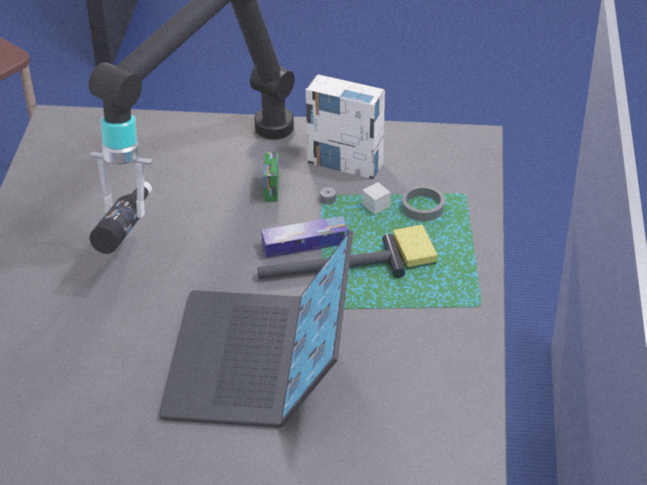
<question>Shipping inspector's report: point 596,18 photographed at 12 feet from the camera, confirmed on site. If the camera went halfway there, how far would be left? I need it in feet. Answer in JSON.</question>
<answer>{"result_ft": 6}</answer>
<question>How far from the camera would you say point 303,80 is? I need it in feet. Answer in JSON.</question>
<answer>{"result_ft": 11.3}</answer>
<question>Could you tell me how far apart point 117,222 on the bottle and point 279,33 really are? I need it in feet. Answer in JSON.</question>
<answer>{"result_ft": 5.7}</answer>
